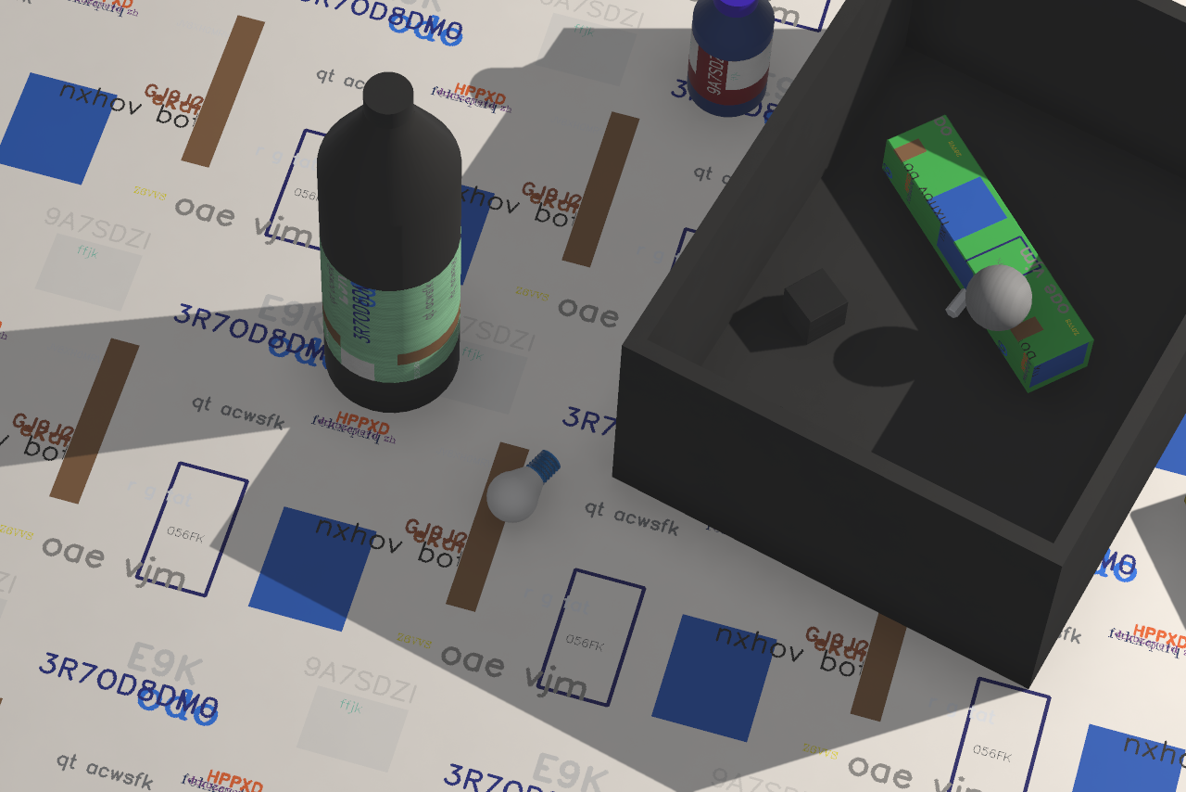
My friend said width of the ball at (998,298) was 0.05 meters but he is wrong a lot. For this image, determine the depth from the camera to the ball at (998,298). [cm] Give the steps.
True size ≈ 4.2 cm
Opposite edges: (965, 297), (1031, 297)
Size in the image = 1031 - 965 = 66 px
Focal length ≈ 4460 px
Distance from the camera = focal length · true size / size in the image = 4460 · 4.2 / 66 = 283.8 cm
